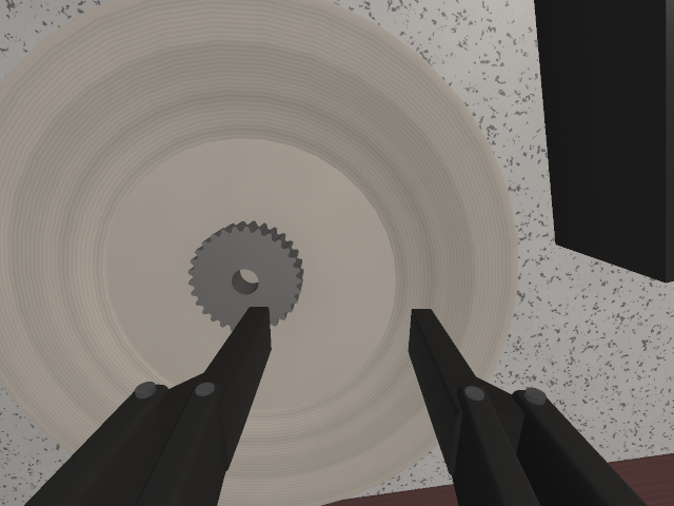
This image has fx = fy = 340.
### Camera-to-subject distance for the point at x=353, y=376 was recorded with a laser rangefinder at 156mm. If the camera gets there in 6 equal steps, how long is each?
26mm

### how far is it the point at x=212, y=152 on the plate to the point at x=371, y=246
73mm

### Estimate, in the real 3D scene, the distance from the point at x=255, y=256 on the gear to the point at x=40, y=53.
92mm

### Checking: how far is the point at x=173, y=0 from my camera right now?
104mm

